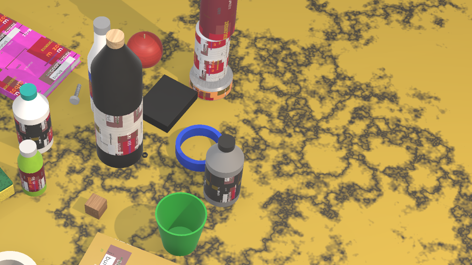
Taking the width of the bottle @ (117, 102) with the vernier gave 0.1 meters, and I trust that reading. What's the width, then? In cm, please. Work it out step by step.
Actual span = 10.0 cm, as given
No estimate is needed, so the answer is 10.0 cm.
